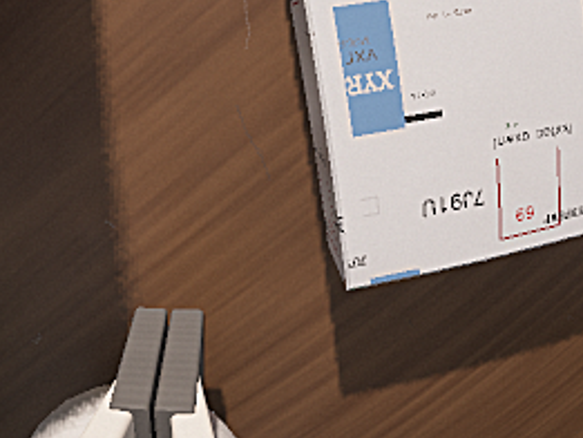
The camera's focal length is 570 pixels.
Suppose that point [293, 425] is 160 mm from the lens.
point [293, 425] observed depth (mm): 160
